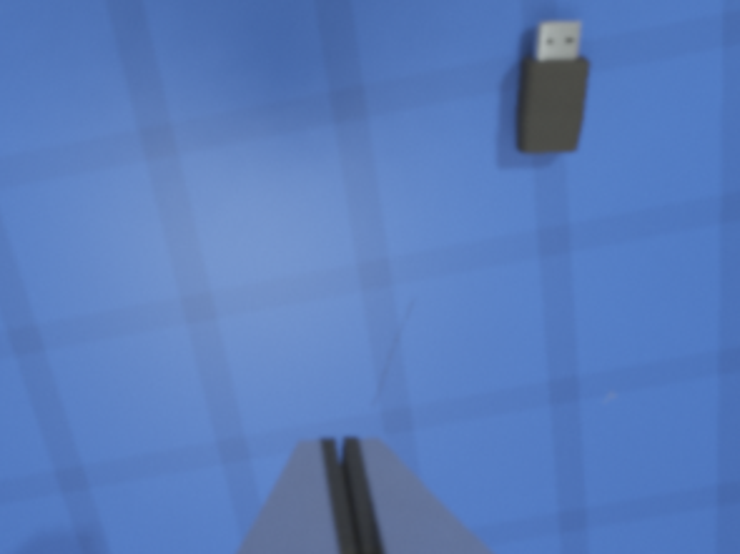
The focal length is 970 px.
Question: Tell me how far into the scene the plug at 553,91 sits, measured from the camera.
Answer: 18.7 cm.

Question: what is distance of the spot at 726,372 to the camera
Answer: 23.1 cm.

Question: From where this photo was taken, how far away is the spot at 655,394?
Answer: 23.1 cm.

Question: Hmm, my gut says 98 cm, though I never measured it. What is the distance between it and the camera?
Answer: 23.1 cm.

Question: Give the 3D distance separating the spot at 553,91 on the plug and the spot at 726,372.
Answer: 8.4 cm.

